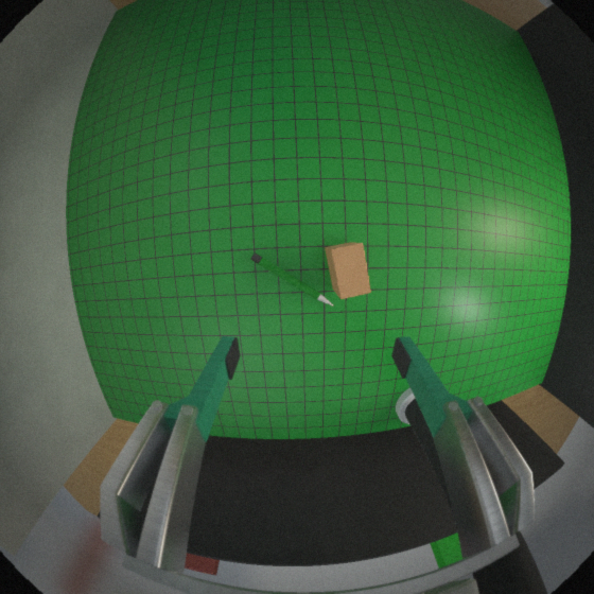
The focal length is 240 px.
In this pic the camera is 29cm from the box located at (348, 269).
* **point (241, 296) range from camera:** 36cm
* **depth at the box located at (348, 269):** 29cm
